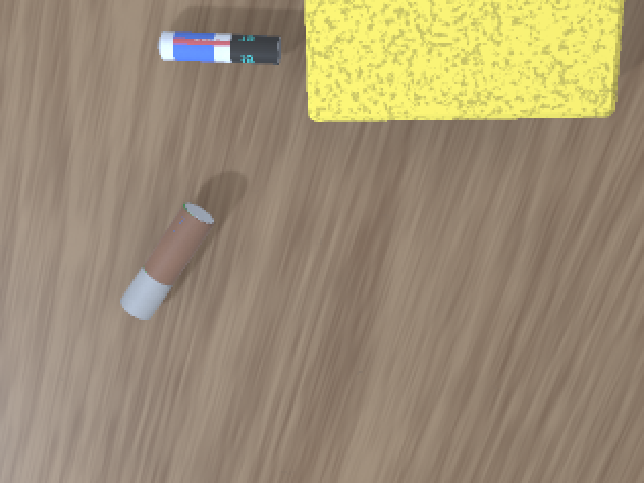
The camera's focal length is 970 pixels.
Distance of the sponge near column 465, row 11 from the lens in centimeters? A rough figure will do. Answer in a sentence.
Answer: The depth is 32 cm.
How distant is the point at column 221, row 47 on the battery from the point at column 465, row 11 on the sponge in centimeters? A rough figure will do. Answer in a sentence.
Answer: I get 9 cm.
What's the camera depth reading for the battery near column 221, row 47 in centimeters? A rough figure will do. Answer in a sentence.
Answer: Its depth is about 36 cm.
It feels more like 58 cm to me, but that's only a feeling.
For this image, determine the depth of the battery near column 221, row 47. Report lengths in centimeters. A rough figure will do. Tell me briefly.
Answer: 36 cm.
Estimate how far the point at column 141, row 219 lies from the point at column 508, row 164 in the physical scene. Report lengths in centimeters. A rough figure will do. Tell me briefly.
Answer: Close to 15 cm.
